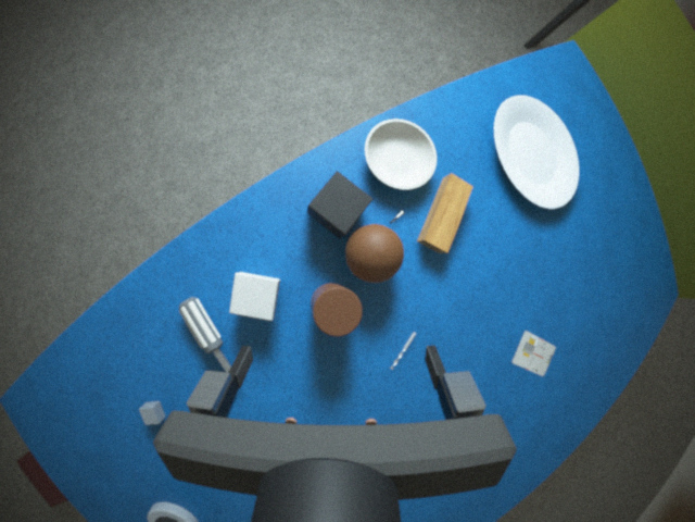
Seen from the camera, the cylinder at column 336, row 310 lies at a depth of 309 mm.
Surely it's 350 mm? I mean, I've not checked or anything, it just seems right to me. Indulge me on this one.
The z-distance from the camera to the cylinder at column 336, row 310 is 309 mm.
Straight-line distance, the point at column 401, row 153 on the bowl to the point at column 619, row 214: 502 mm.
